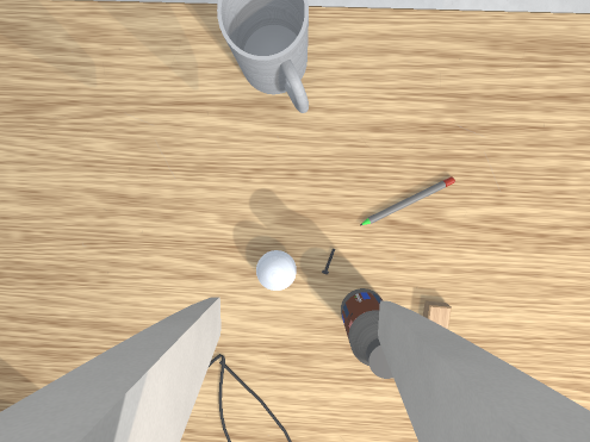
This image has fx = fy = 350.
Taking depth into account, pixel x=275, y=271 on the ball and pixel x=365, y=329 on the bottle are 103 mm apart.
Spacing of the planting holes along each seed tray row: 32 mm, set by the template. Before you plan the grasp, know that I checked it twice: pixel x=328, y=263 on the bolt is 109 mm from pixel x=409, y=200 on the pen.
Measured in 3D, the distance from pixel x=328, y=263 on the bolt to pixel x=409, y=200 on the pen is 109 mm.
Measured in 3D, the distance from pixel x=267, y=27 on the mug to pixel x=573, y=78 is 314 mm.
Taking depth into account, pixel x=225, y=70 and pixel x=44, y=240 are 277 mm apart.
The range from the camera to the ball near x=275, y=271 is 345 mm.
